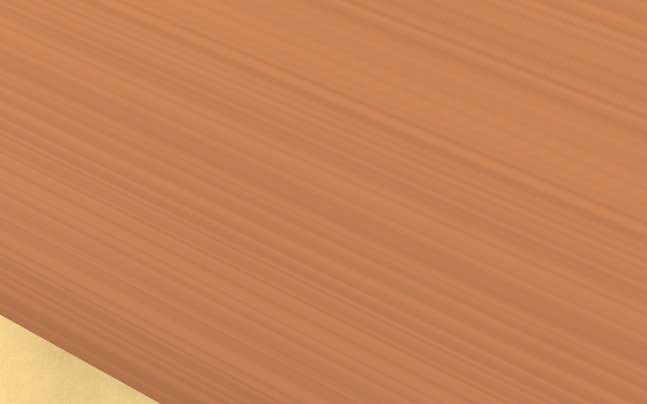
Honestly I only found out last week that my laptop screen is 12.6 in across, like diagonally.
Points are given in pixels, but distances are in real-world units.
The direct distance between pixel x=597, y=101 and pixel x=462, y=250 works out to 2.5 in.
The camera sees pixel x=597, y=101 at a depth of 11.7 in.
